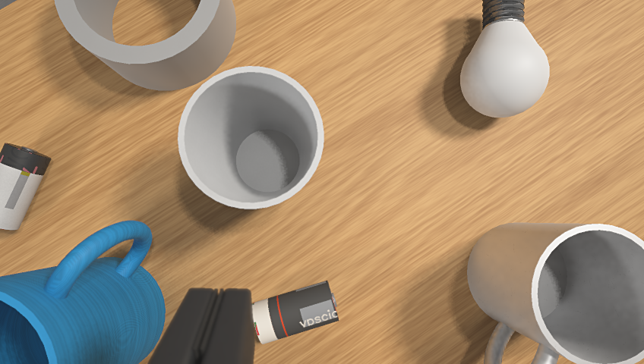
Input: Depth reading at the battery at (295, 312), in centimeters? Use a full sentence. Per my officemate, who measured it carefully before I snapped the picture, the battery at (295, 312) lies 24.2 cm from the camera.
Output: The camera is separated from the battery at (295, 312) by 24.2 cm.
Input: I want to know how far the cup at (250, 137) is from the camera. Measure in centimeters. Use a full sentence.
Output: The camera depth at the cup at (250, 137) is 27.3 cm.
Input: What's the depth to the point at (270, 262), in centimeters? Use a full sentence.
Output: The point at (270, 262) is at a depth of 27 cm.
